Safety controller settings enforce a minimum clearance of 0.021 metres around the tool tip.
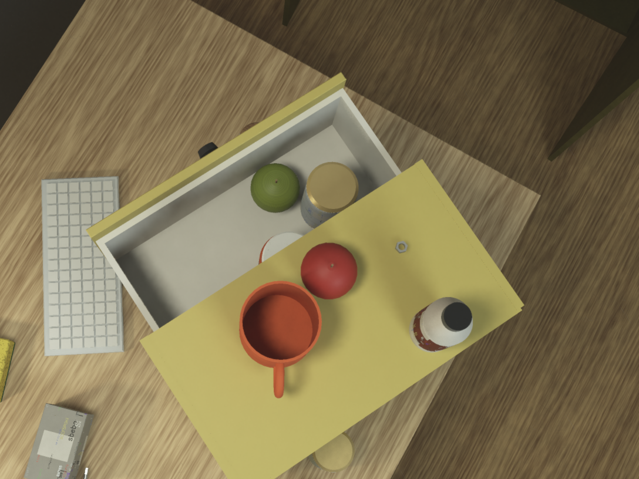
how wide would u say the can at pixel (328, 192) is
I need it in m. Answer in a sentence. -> I'd say 0.062 metres.
